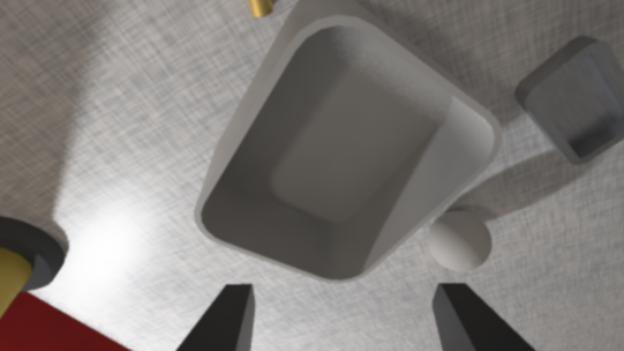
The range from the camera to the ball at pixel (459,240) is 30 cm.
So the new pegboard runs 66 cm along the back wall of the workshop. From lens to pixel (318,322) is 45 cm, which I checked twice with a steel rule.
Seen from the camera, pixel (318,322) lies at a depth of 45 cm.
